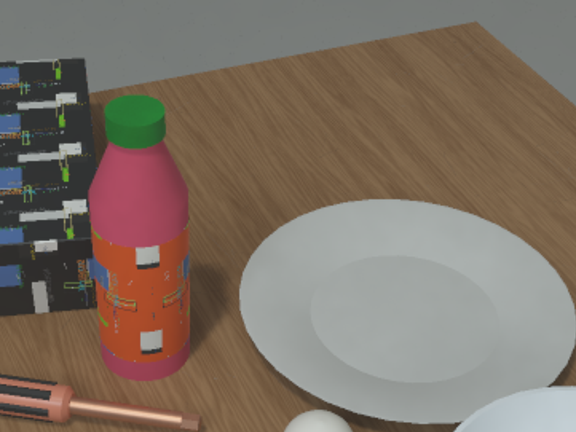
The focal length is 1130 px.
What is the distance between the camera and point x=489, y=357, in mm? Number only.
670
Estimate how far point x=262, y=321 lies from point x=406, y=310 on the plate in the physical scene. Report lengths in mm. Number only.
94
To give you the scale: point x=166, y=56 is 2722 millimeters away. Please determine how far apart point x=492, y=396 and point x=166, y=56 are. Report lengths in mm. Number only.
2182
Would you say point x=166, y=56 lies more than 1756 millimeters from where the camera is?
yes
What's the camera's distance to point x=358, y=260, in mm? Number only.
738
